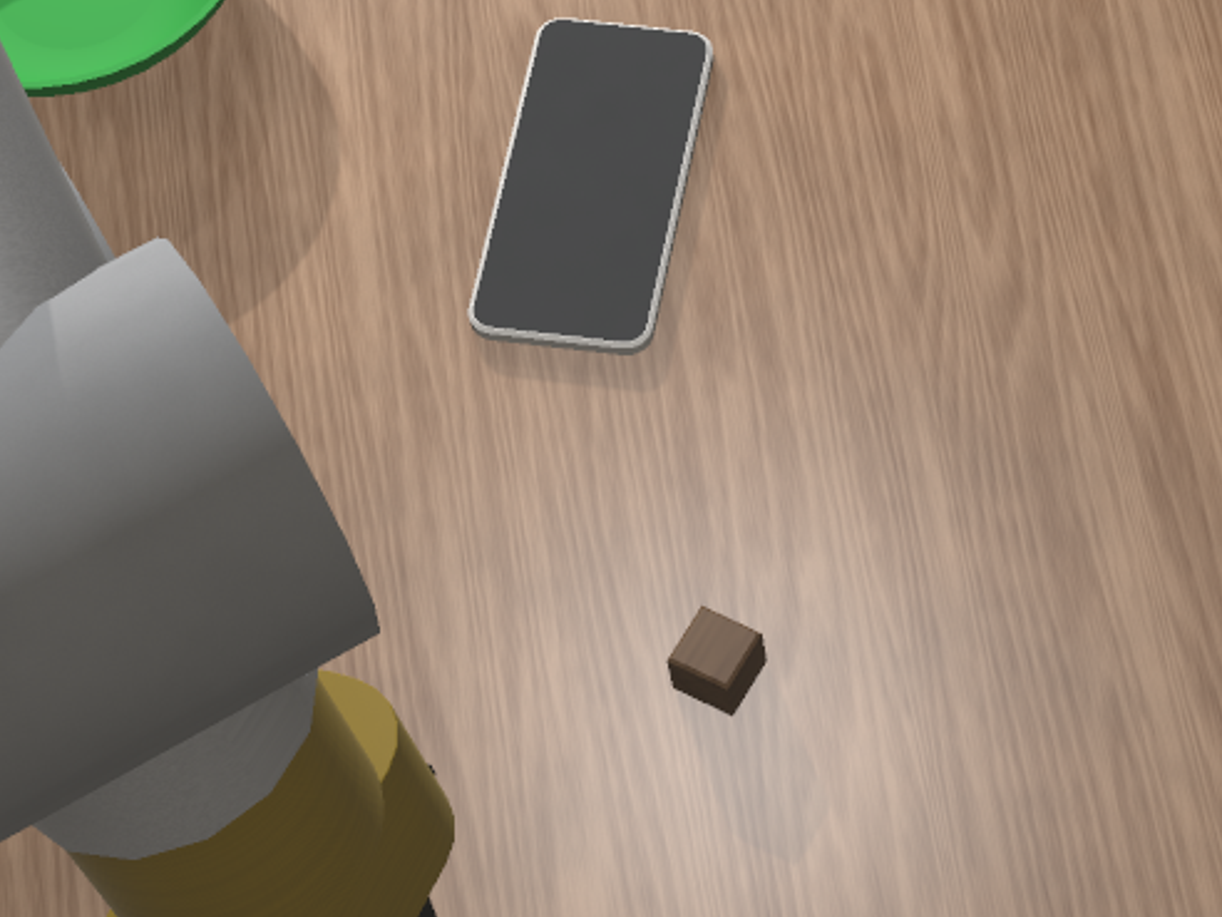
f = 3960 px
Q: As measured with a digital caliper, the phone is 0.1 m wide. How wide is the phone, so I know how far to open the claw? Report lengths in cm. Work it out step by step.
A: True size ~ 10.0 cm (given)
No estimate is needed, so the answer is 10.0 cm.
